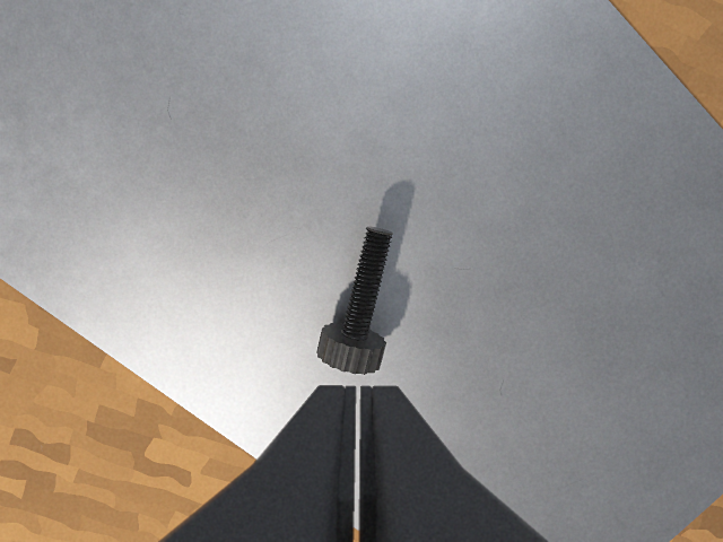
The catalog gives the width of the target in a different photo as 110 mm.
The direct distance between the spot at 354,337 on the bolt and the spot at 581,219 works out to 115 mm.
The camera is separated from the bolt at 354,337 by 194 mm.
